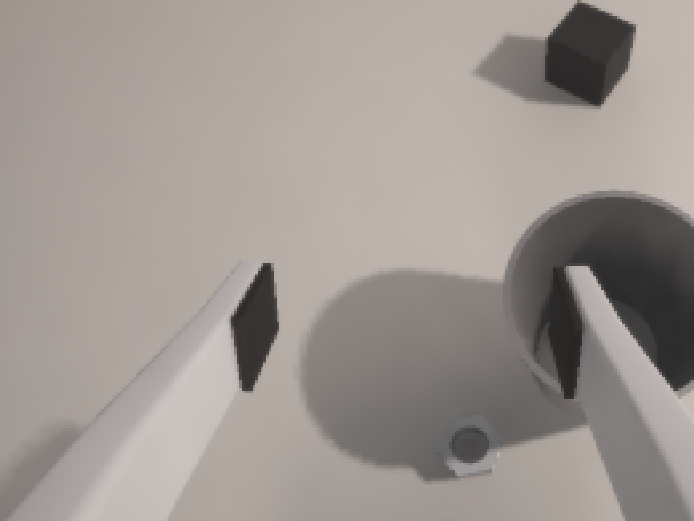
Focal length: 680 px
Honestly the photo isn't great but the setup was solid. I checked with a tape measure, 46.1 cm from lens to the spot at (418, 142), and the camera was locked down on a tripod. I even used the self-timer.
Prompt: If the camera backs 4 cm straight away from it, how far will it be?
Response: 50.1 cm

